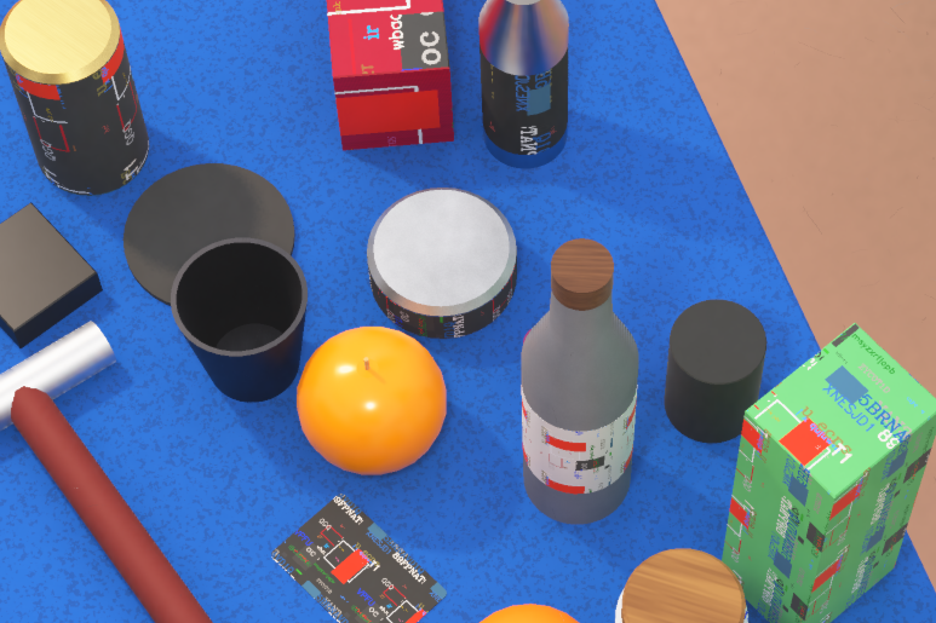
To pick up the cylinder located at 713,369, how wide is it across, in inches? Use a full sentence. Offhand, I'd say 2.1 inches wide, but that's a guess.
The cylinder located at 713,369 measures 2 inches across.
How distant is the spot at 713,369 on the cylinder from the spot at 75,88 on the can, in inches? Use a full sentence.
As the crow flies, the spot at 75,88 on the can to the spot at 713,369 on the cylinder is 15 inches.
